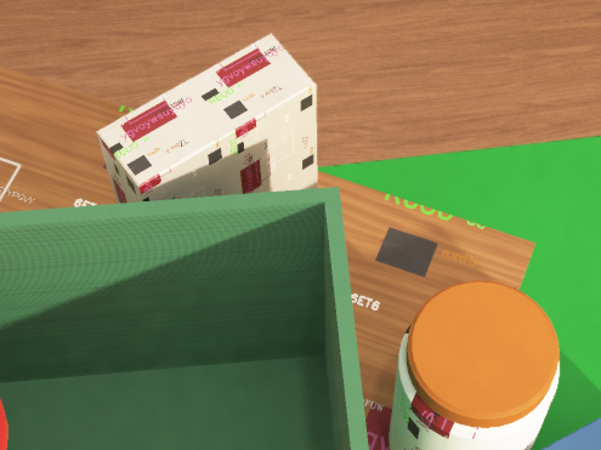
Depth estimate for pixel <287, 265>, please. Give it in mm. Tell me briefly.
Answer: Pixel <287, 265> sits about 604 mm away.
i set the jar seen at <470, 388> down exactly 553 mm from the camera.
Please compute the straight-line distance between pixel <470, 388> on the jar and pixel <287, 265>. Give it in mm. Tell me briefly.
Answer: I get 110 mm.
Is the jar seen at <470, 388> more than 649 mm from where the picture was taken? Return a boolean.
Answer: false
